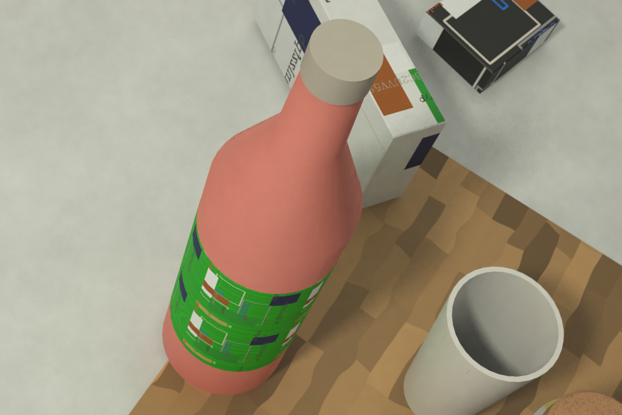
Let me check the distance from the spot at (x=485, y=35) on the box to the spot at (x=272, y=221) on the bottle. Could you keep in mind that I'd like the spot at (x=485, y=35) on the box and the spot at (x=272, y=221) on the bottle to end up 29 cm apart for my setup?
37.7 cm.
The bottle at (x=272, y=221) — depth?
51.3 cm.
